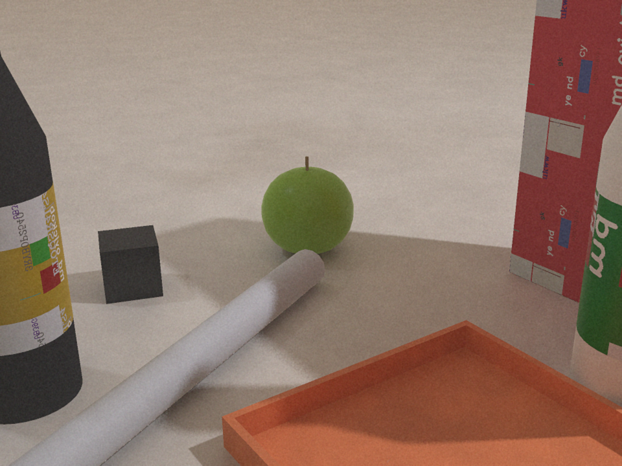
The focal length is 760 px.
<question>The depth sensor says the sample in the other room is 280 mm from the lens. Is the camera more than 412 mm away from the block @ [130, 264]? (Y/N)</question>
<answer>Y</answer>
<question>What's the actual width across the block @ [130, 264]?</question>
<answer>37 mm</answer>
